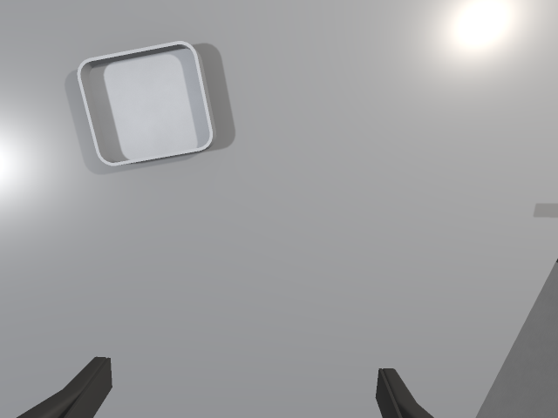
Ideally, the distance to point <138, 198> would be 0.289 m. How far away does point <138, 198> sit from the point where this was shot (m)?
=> 0.377 m
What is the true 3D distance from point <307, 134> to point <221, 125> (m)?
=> 0.081 m
